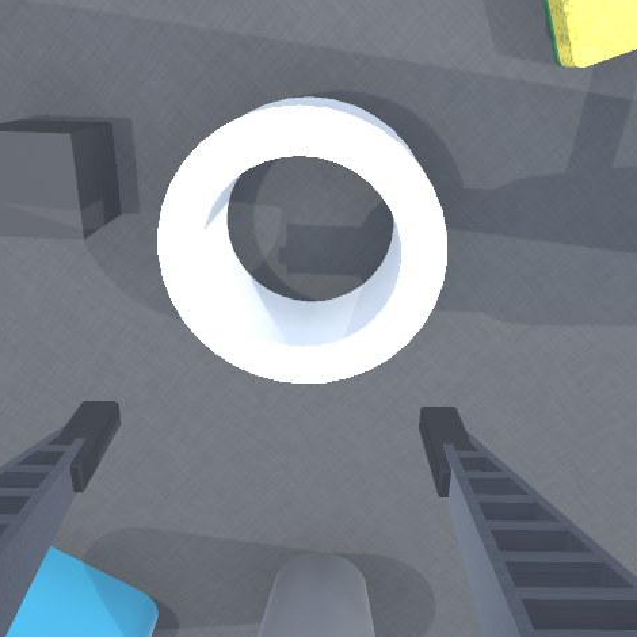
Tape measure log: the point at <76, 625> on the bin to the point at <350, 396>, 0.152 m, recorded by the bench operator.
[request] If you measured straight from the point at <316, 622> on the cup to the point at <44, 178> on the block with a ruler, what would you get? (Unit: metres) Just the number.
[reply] 0.185
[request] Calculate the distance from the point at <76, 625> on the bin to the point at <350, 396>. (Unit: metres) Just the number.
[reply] 0.152
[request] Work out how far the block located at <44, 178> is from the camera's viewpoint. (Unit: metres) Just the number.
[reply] 0.173
